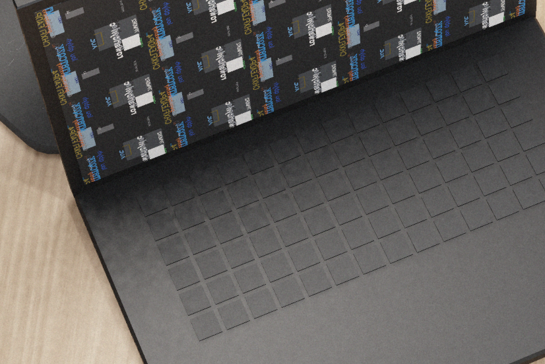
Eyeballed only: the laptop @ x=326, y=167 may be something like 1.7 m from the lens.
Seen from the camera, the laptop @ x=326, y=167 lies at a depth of 1.33 m.
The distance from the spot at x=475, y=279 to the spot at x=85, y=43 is 0.3 m.
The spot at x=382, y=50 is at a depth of 1.34 m.
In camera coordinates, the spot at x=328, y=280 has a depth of 1.3 m.
